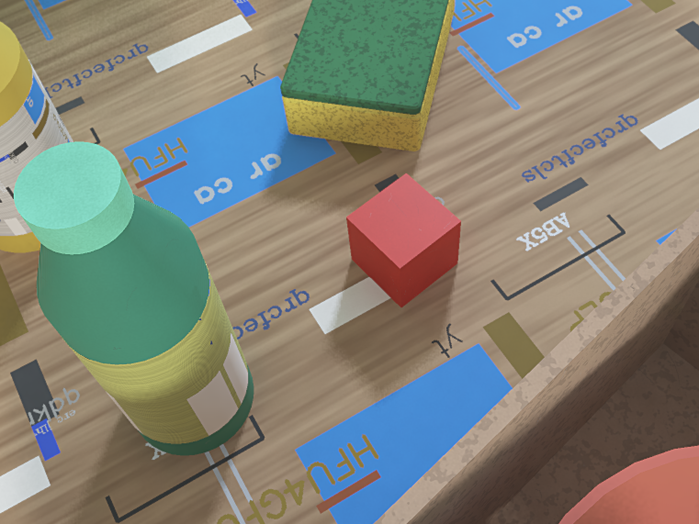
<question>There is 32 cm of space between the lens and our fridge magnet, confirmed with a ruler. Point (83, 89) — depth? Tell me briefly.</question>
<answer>Maybe 46.4 cm.</answer>
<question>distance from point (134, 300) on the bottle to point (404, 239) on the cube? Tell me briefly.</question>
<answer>About 13.7 cm.</answer>
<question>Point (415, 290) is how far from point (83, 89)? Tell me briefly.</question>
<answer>Just about 22.3 cm.</answer>
